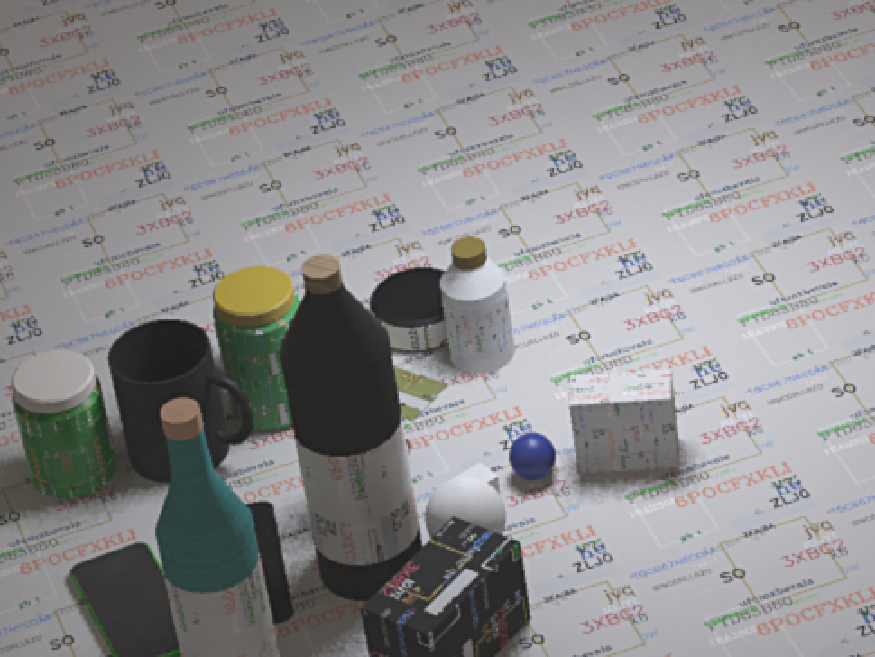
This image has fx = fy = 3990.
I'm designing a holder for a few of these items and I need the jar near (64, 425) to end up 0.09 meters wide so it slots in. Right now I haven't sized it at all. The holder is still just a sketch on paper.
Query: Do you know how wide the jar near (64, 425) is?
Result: 0.07 meters
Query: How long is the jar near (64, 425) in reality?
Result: 0.12 meters
